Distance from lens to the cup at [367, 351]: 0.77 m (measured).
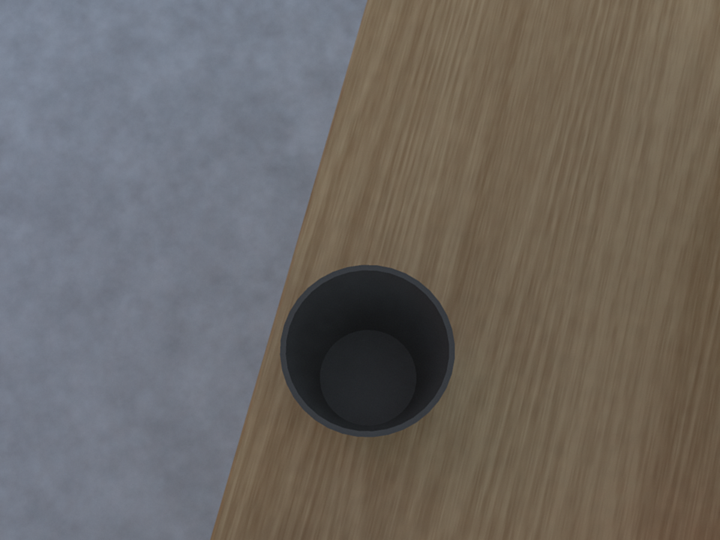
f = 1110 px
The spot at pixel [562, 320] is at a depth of 0.78 m.
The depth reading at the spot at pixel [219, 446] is 1.62 m.
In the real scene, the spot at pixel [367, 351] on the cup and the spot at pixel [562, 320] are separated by 0.14 m, point to point.
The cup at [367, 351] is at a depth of 0.77 m.
